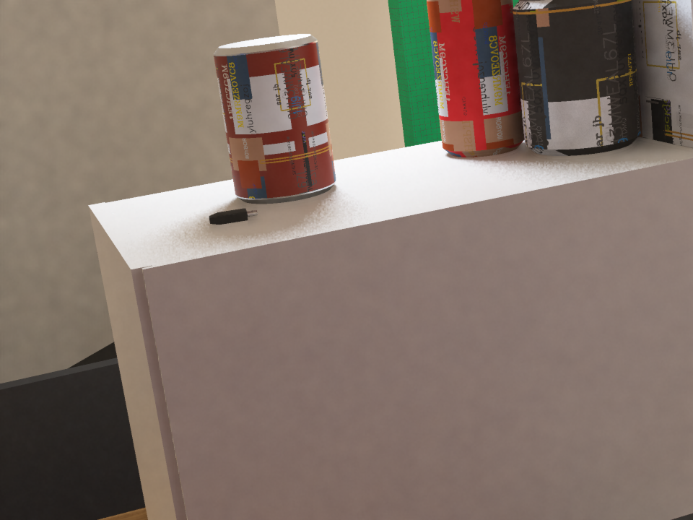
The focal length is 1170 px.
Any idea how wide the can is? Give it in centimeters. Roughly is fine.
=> 7cm.
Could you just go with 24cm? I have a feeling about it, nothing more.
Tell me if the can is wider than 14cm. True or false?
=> False.
